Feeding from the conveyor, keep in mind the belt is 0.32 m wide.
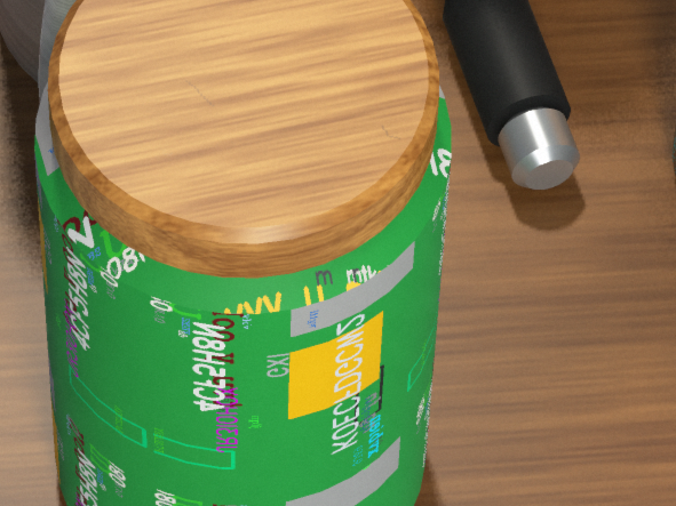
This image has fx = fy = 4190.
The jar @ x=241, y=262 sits 0.723 m from the camera.
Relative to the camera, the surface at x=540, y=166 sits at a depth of 0.874 m.
